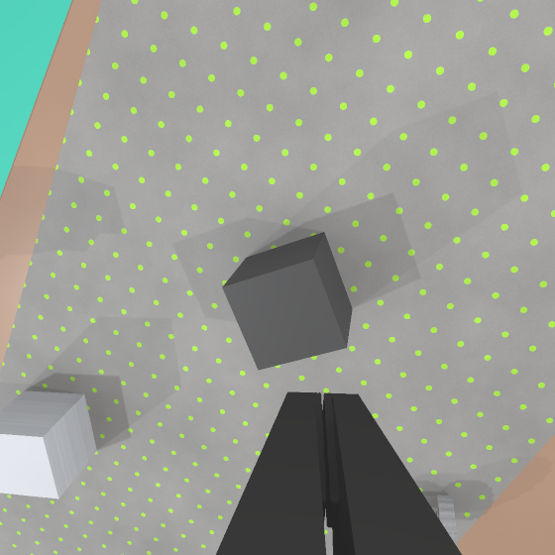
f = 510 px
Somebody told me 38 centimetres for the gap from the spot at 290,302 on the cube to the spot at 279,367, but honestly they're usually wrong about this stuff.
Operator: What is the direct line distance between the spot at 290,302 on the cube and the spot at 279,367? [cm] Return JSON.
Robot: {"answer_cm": 7.6}
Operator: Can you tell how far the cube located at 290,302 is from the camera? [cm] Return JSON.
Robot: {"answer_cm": 23.2}
